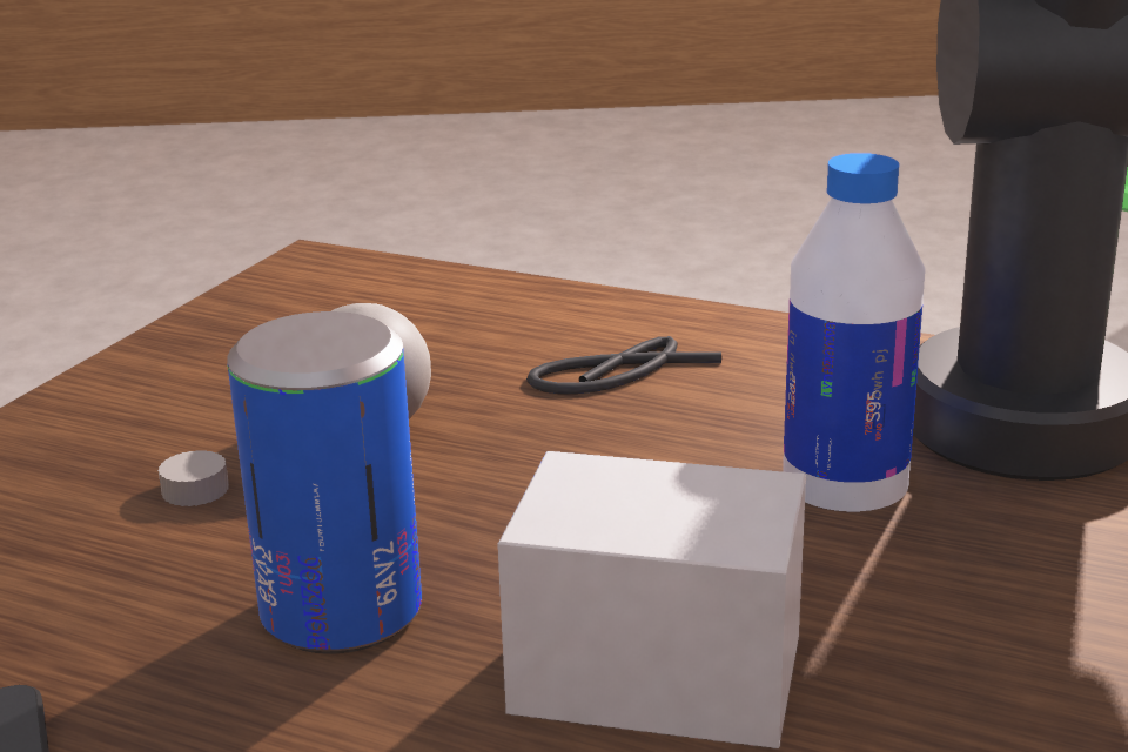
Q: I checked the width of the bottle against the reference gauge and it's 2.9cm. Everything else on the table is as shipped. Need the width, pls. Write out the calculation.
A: Real size = 2.9 cm (as stated)
No estimate is needed, so the answer is 2.9 cm.
